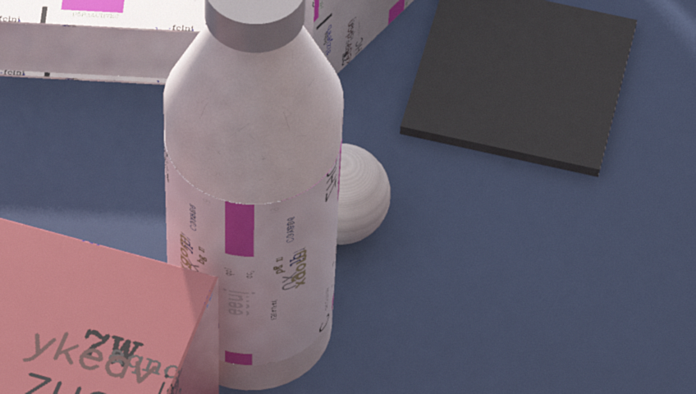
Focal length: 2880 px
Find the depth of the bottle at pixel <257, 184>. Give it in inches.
About 34.5 in
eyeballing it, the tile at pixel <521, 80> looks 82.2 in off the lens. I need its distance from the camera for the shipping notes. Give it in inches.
About 41.2 in
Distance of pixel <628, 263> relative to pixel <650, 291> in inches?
About 0.5 in
